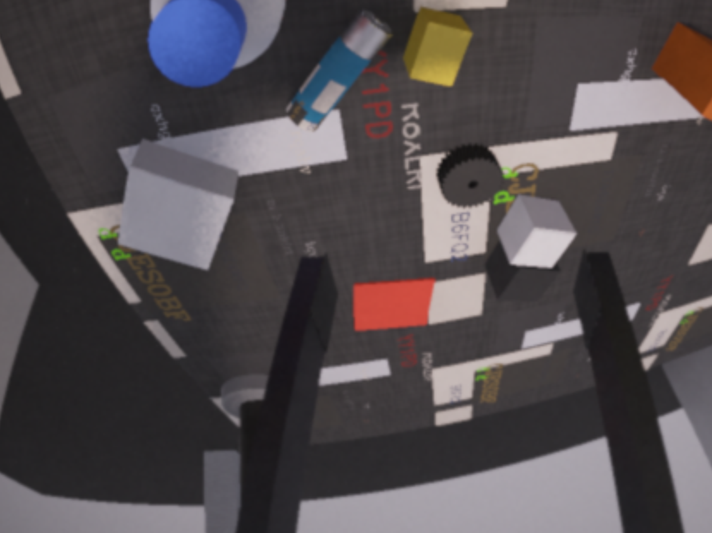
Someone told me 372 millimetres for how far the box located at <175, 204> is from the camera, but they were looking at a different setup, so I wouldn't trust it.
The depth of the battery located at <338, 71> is 225 millimetres.
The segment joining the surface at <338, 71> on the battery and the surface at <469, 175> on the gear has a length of 112 millimetres.
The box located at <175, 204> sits 274 millimetres from the camera.
